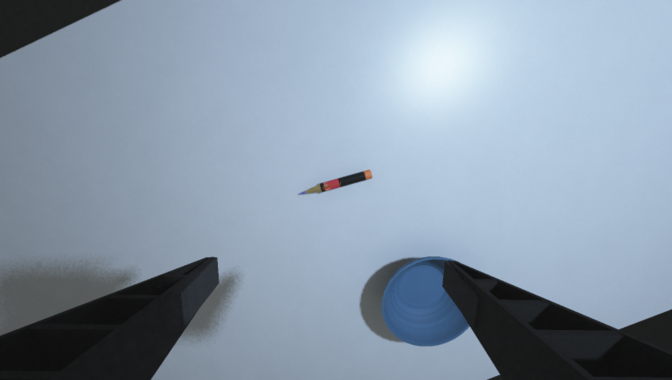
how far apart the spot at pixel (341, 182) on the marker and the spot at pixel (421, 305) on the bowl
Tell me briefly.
Around 8.1 inches, point to point.
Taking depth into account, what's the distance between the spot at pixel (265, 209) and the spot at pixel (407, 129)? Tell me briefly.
Somewhere around 7.8 inches.
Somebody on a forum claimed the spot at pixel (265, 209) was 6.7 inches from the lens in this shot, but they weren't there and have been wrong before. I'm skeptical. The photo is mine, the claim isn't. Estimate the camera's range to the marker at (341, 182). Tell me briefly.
Somewhere near 12.3 inches.
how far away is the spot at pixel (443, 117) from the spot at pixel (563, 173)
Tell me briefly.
Just about 6.9 inches.
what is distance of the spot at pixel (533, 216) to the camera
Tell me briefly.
Looks like 13.5 inches.
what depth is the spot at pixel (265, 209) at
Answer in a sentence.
I'd say 12.8 inches.
